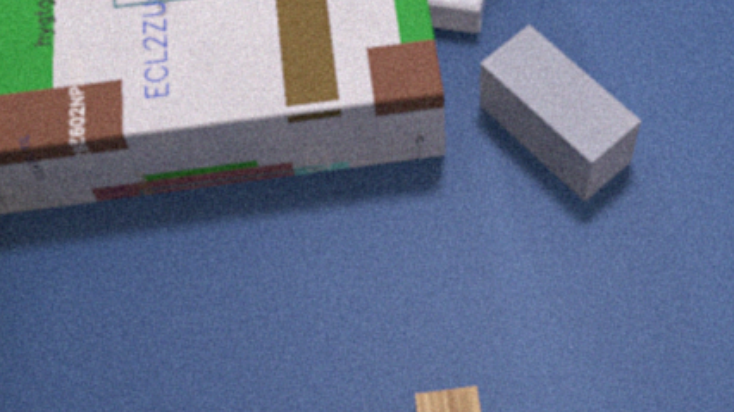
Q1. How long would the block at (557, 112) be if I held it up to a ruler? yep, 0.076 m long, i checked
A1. 0.076 m

